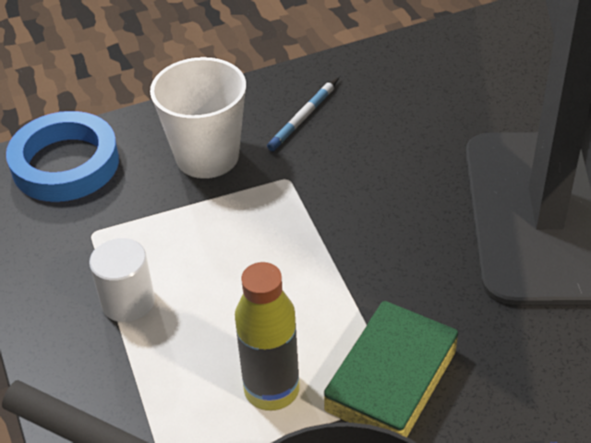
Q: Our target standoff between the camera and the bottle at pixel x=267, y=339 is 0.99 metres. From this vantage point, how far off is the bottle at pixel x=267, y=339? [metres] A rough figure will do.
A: 0.78 metres
